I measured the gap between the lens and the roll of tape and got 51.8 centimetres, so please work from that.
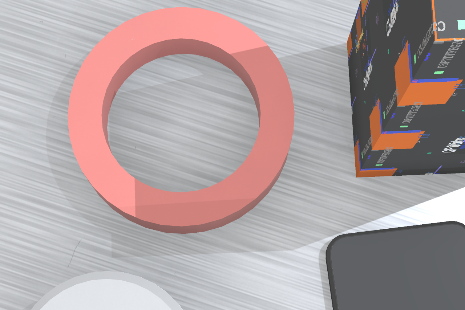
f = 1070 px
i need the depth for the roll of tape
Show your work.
Depth = 51.8 cm, as given
No estimate is needed, so the answer is 51.8 cm.
